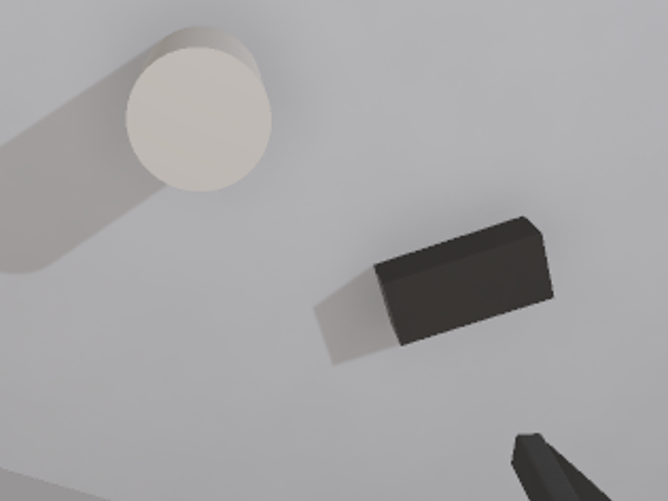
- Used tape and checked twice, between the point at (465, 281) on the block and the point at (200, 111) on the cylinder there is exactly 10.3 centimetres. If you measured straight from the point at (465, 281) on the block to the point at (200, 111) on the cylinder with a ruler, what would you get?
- 10.3 centimetres.
